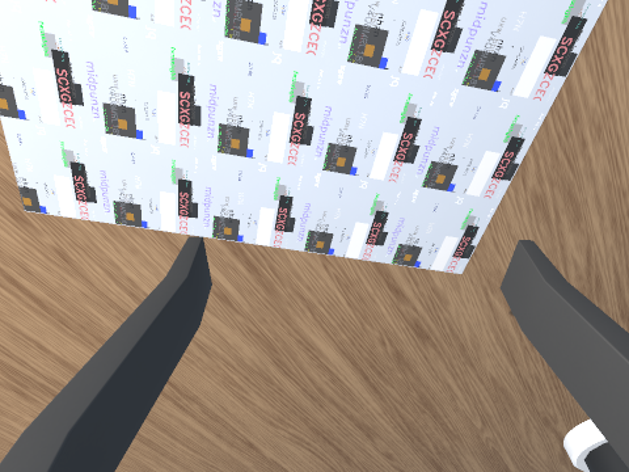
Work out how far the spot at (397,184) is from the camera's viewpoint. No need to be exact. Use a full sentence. Relative to the camera, the spot at (397,184) sits at a depth of 10 in.
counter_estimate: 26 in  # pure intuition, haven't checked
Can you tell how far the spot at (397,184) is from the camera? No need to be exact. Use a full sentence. The camera depth at the spot at (397,184) is 10 in.
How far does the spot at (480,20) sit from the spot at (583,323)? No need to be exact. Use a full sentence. Measured point to point, the spot at (583,323) and the spot at (480,20) are 6 in apart.
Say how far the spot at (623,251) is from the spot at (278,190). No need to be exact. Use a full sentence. From the spot at (623,251) to the spot at (278,190) it is 10 in.
